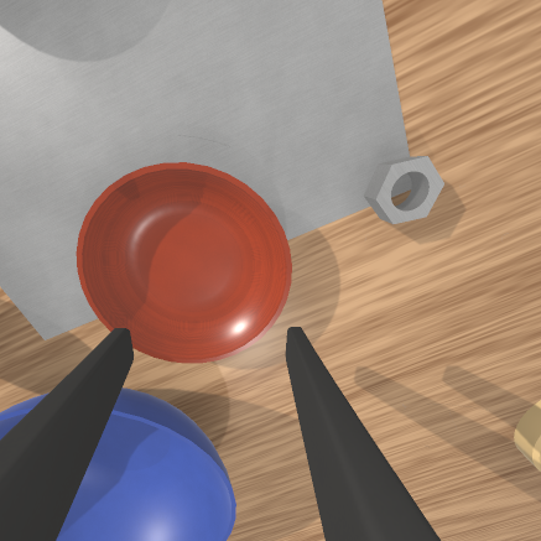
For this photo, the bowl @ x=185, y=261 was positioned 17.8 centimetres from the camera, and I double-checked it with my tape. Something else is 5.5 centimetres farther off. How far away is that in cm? 23.3 centimetres
